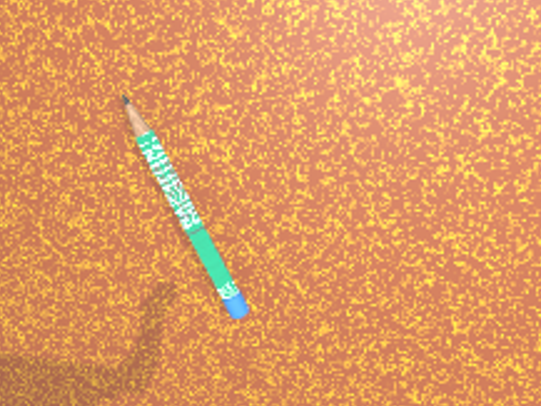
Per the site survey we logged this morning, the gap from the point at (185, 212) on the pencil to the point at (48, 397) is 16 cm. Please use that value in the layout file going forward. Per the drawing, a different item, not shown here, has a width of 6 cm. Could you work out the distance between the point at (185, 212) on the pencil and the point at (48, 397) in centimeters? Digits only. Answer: 16
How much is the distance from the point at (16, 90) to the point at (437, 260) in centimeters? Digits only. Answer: 17.3
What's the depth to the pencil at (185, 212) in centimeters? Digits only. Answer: 24.8
